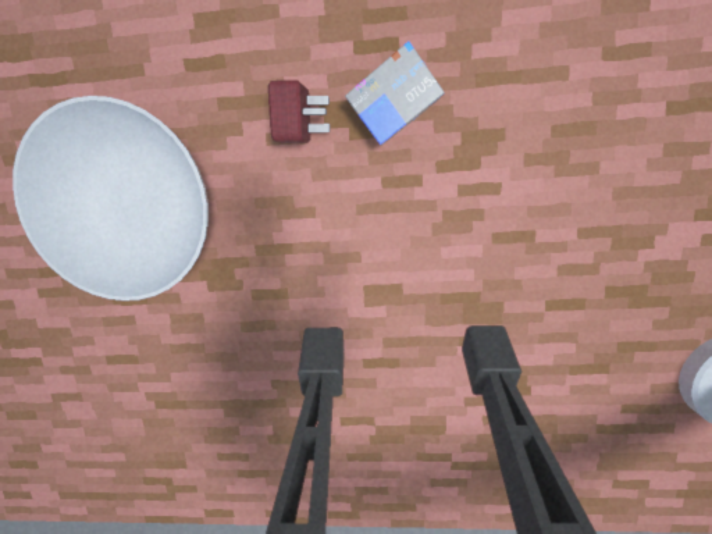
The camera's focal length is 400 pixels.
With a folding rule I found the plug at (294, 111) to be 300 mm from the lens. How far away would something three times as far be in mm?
Going by the figure you gave, it's 900 mm.
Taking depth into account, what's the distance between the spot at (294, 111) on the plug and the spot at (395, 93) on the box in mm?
I get 78 mm.
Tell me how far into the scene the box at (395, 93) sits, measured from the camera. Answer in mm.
Depth: 299 mm.
